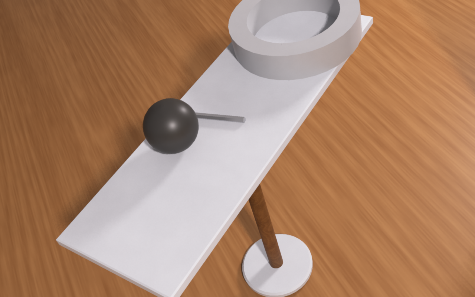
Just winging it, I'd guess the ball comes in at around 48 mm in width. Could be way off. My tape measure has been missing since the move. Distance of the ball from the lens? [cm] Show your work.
Actual span ≈ 3.9 cm
Endpoints: (150, 106), (190, 145)
Span in pixels = √((190 - 150)² + (145 - 106)²) = 56 px
Focal length ≈ 580 px
Depth = focal length · actual span / span in pixels = 580 · 3.9 / 56 = 40.4 cm
